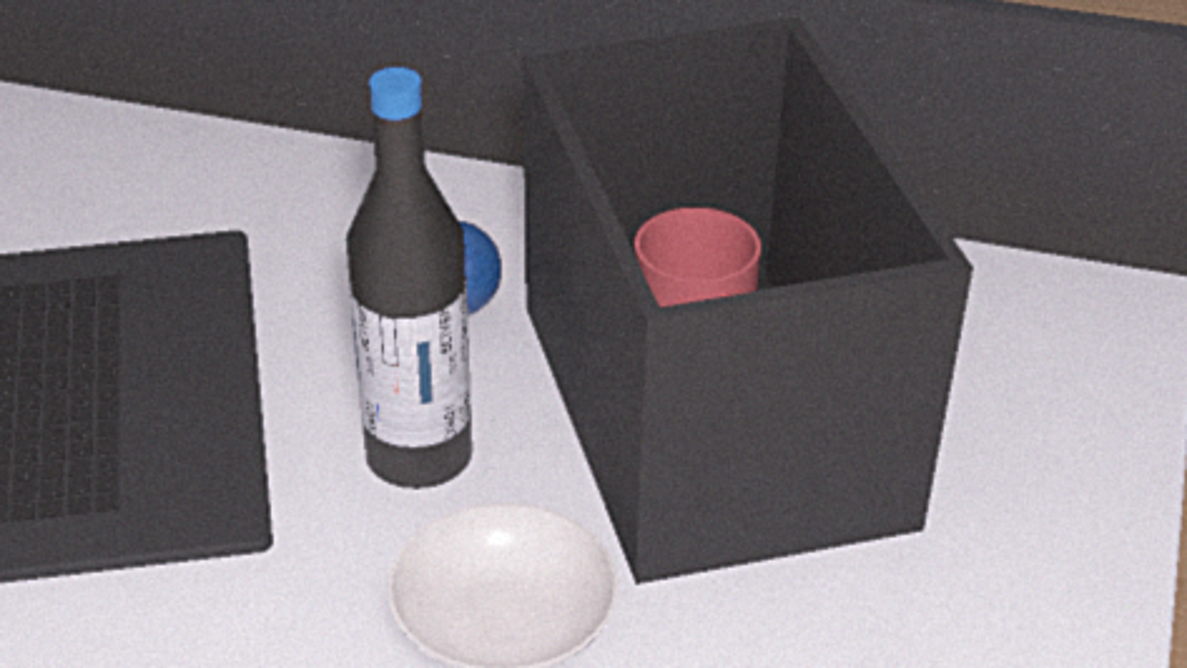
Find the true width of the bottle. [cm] About 7.4 cm
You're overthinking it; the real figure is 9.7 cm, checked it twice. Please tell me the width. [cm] 9.7 cm
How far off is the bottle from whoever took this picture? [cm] About 157.7 cm
